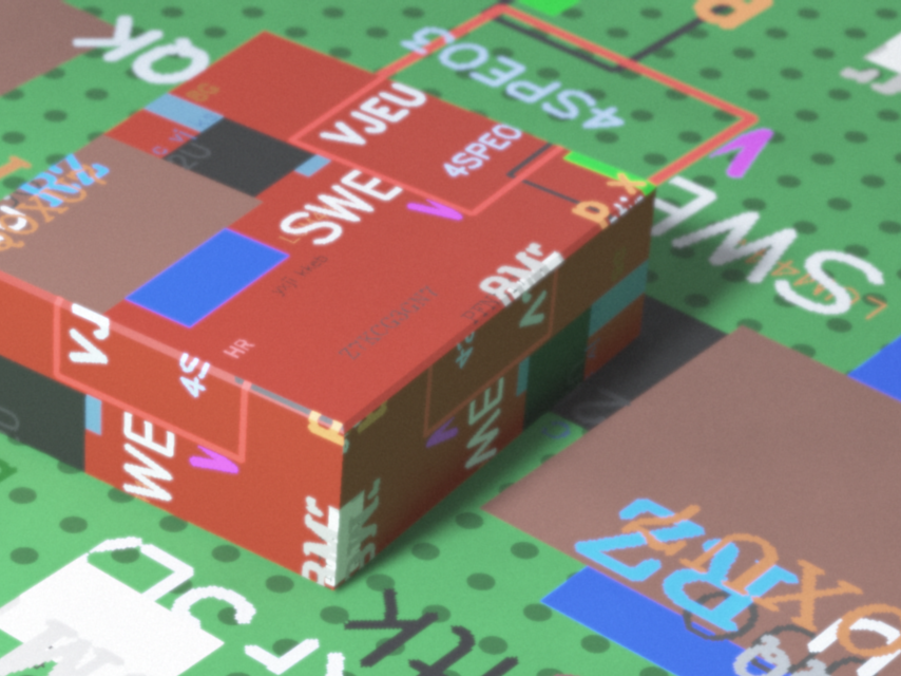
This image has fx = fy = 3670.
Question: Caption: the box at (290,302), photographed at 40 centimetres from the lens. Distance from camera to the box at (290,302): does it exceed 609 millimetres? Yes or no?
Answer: No.

